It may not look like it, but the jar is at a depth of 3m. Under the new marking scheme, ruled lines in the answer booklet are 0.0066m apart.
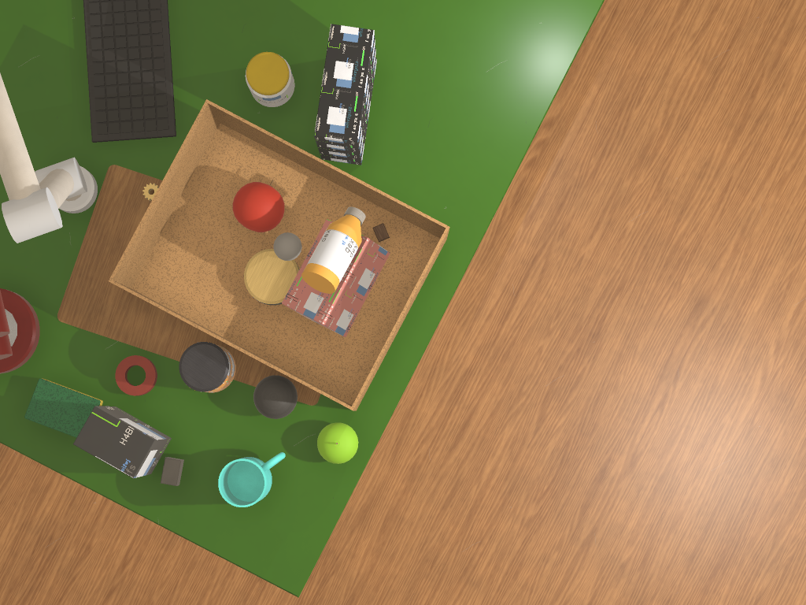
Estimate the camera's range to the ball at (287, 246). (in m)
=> That's 3.01m.
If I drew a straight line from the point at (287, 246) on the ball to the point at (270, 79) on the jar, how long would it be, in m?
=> It comes to 0.3m.
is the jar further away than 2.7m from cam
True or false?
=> True
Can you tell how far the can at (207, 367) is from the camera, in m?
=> 2.95m from the camera.
